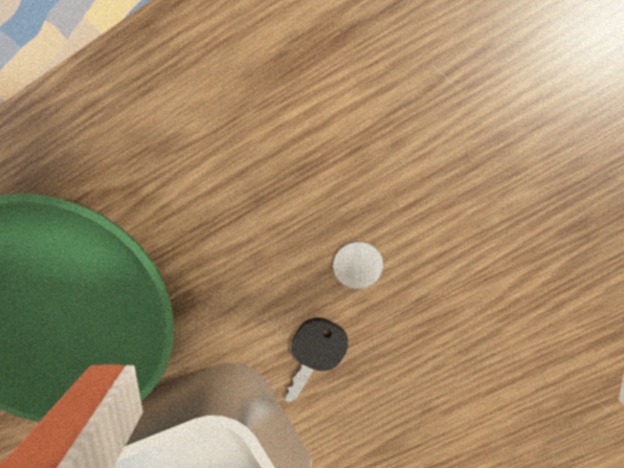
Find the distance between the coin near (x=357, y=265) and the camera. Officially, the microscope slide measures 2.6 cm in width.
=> 19.4 cm
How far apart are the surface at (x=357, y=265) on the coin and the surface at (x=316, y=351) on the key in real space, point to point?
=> 4.3 cm
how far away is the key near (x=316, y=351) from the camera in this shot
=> 20.5 cm
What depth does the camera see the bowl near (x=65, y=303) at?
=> 20.1 cm
